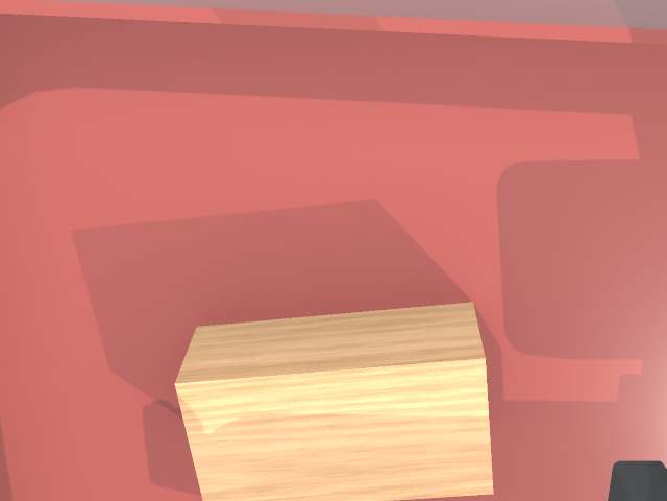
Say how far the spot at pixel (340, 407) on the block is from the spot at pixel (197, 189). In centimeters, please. ~6.1 cm
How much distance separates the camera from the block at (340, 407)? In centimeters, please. ~19 cm
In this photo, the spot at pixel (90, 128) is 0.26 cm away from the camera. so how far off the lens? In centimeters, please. 0.26 cm can't be right. It looks like about 19.2 cm.
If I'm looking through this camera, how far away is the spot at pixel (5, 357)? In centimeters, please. ~22 cm
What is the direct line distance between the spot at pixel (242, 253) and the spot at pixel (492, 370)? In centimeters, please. ~7.1 cm
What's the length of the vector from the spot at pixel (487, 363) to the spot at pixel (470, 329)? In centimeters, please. ~2.3 cm
